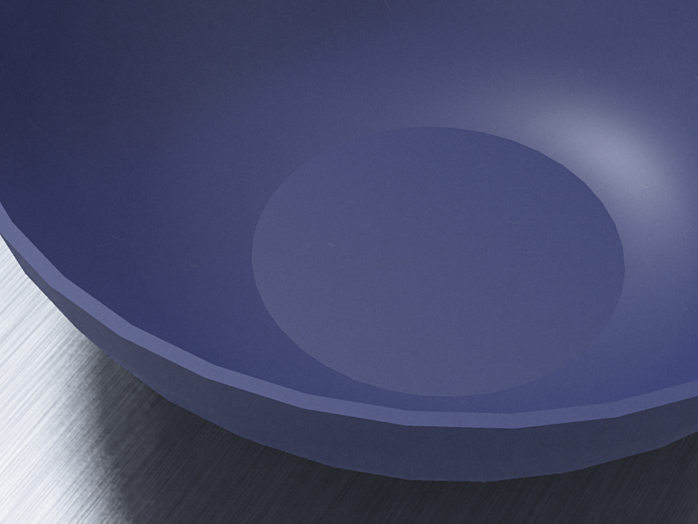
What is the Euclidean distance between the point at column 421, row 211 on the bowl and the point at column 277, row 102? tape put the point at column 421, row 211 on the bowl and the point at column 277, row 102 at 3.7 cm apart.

3.7 cm

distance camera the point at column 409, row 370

approx. 33.8 cm

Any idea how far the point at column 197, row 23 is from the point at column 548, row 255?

approx. 7.9 cm

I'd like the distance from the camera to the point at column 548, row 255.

approx. 35.7 cm

